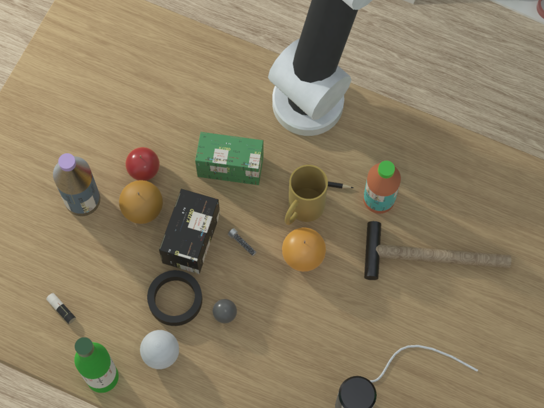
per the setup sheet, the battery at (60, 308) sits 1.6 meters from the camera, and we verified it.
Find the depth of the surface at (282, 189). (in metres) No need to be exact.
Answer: 1.7
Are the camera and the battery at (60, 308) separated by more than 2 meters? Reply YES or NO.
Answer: NO
